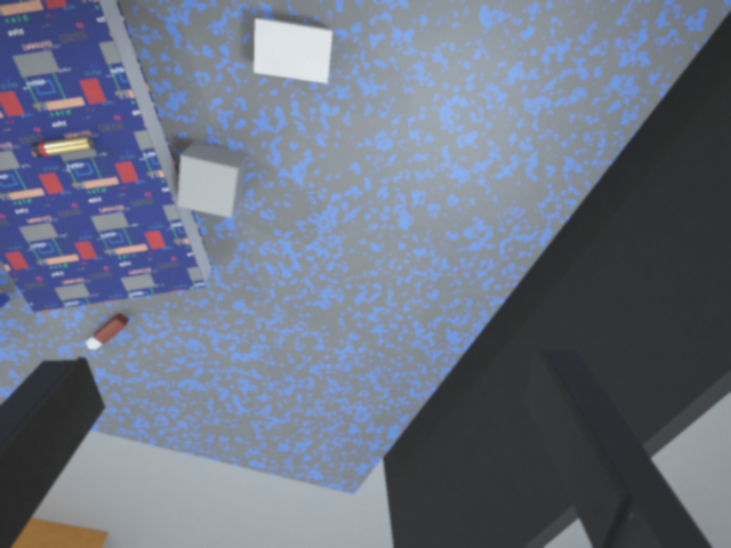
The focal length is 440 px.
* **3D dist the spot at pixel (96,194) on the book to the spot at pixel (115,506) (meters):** 2.246
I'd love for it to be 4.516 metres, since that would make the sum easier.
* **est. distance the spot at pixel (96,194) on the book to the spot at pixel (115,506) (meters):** 2.246
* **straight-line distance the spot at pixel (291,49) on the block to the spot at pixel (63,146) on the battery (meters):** 0.192
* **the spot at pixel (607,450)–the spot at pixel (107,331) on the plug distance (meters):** 0.51
